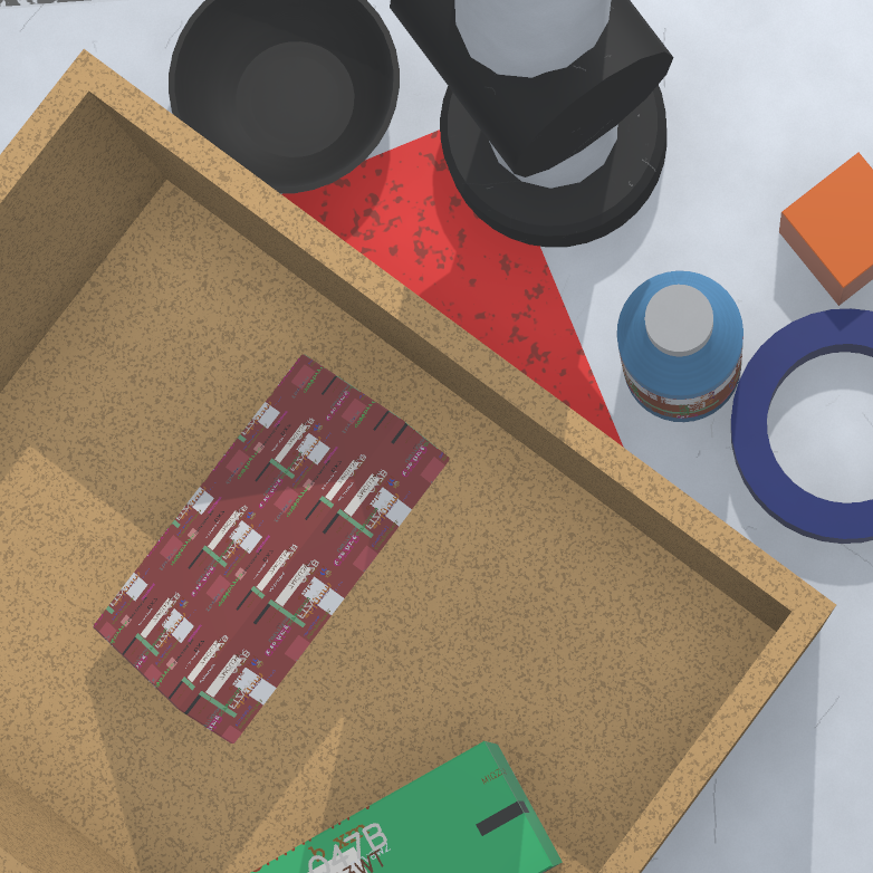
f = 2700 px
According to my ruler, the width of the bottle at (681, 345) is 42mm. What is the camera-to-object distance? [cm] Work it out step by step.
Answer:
True size ≈ 4.2 cm (as stated)
Edge pixels: (619, 346), (741, 346)
Size in pixels = 741 - 619 = 122 px
Distance = focal length × true size / size in pixels = 2700 × 4.2 / 122 = 93.0 cm
